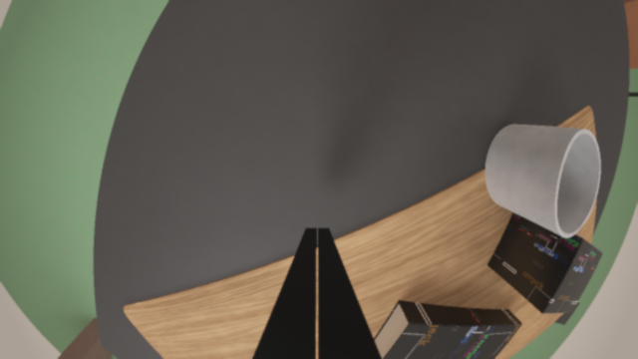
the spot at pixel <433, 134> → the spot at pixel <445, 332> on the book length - 17.9 centimeters
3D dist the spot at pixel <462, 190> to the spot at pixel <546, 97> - 15.4 centimeters
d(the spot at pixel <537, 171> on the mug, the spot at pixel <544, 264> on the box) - 8.5 centimeters
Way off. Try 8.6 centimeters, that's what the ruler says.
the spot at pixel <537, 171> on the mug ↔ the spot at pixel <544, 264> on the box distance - 8.6 centimeters
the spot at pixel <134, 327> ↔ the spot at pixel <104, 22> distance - 176.1 centimeters
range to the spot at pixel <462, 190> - 18.3 centimeters
